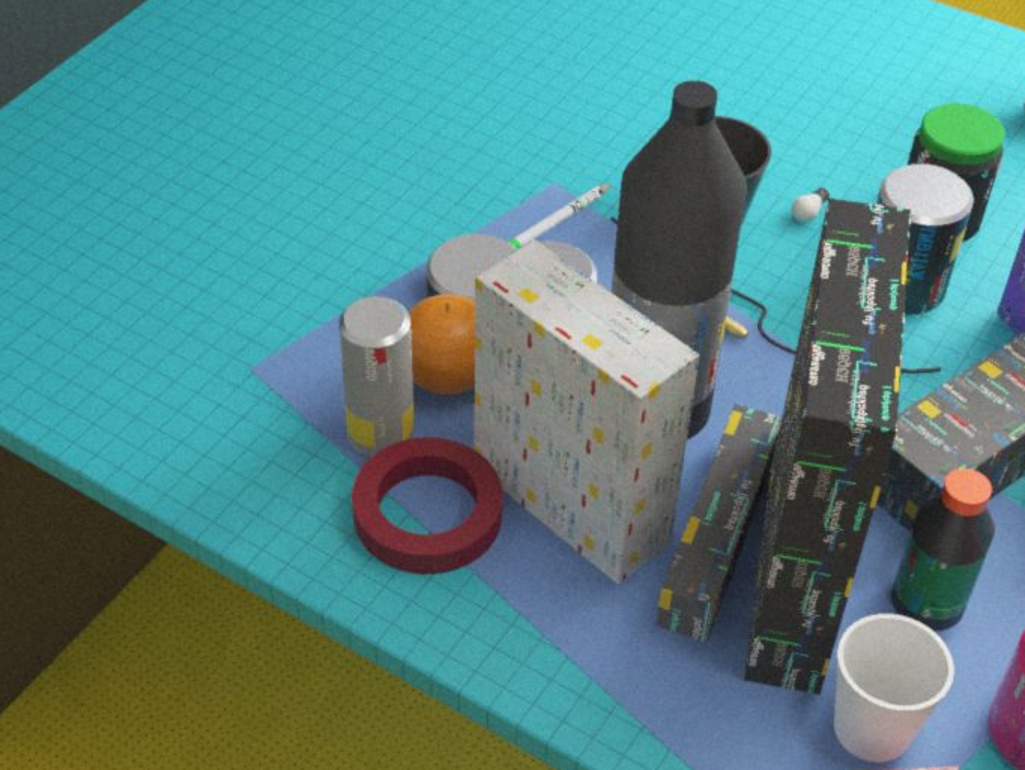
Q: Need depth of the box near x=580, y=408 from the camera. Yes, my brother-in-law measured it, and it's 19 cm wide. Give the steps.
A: Real span ≈ 19.0 cm (as stated)
Edges: (475, 319), (678, 486)
Span in pixels = √((678 − 475)² + (486 − 319)²) = 263 px
Focal length ≈ 1660 px
Distance from the camera = focal length × real span / span in pixels = 1660 × 19.0 / 263 = 119.9 cm
